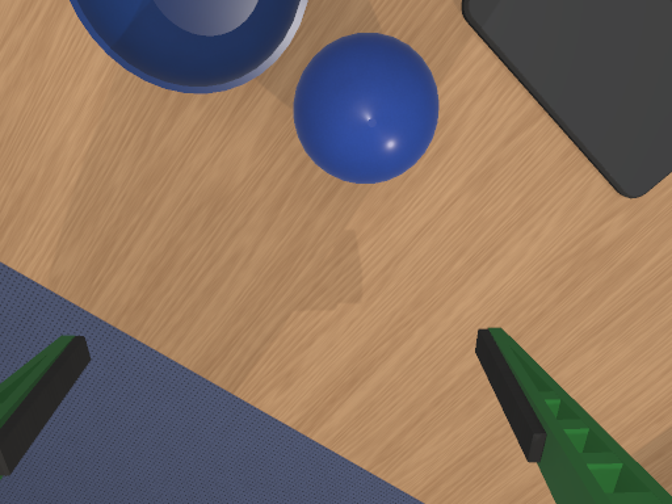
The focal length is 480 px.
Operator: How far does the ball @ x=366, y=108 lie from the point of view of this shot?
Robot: Roughly 18.9 centimeters.
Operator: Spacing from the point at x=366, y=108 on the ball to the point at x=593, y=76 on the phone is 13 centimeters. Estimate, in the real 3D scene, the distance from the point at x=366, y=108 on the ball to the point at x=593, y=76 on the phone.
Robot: Based on your figure, 13 centimeters.
